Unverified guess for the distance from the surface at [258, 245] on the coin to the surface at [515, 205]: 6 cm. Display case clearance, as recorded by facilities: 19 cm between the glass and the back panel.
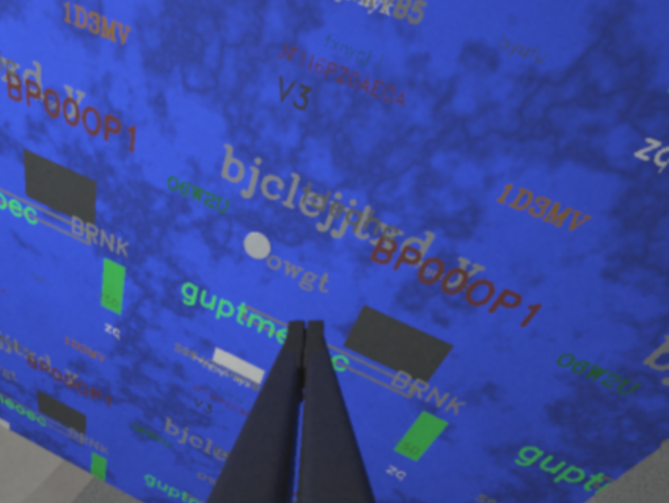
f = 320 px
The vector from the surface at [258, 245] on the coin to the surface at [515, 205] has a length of 18 cm.
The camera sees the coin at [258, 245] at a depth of 24 cm.
